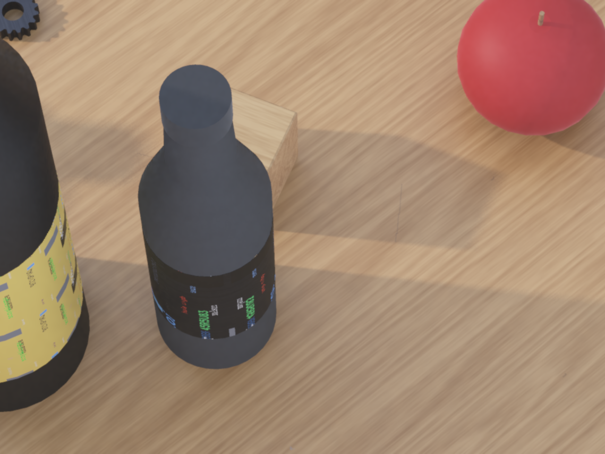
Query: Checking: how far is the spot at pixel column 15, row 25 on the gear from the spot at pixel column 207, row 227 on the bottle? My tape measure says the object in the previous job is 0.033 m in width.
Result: 0.26 m.
